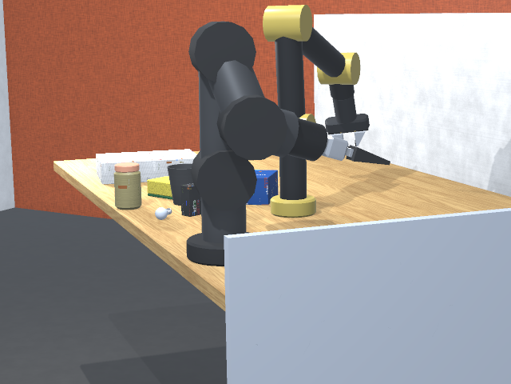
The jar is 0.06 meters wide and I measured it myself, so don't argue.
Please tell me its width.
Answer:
0.06 meters
